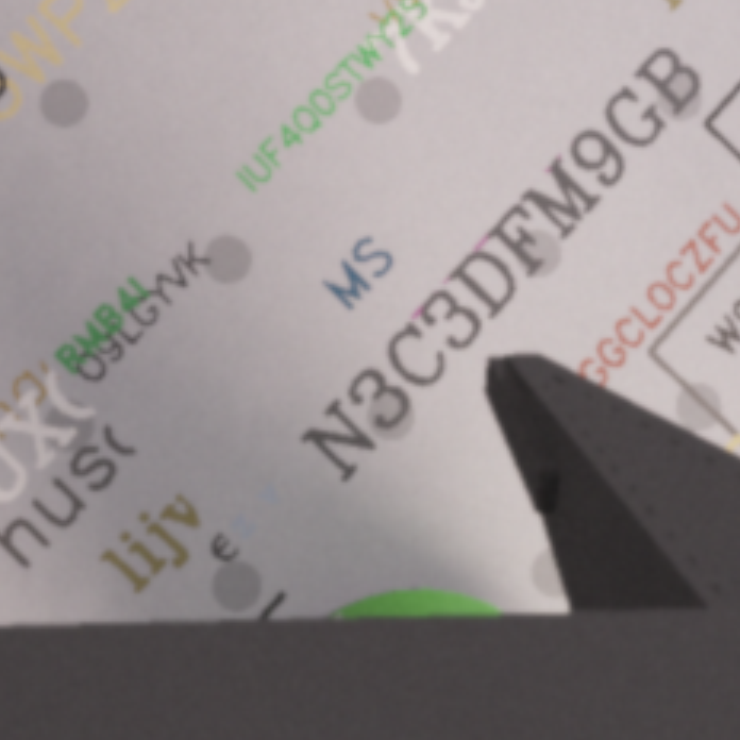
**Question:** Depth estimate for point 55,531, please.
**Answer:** around 9 inches

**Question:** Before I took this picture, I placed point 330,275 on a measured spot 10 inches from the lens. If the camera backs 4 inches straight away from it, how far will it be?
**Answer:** 14 inches

